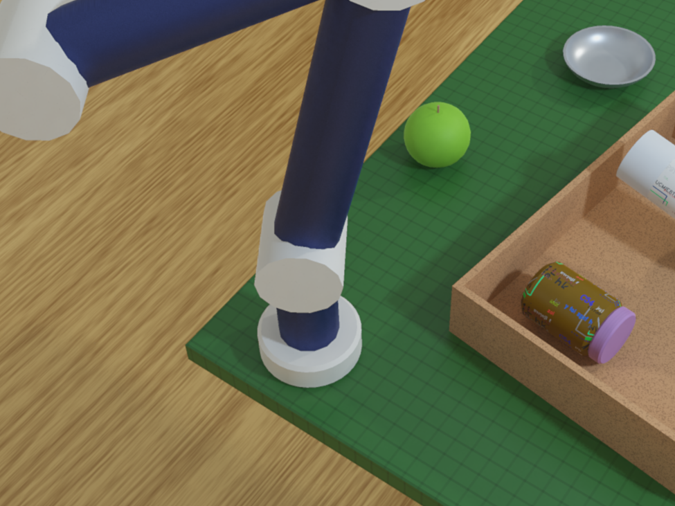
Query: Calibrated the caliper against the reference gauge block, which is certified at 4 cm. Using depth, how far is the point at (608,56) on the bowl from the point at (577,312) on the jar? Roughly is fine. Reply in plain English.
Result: approx 47 cm
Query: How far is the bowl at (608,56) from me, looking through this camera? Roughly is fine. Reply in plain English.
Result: It's about 144 cm away.
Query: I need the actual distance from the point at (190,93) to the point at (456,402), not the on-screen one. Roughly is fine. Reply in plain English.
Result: That's roughly 150 cm.
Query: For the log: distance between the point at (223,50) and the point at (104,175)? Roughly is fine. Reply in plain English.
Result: Just about 44 cm.
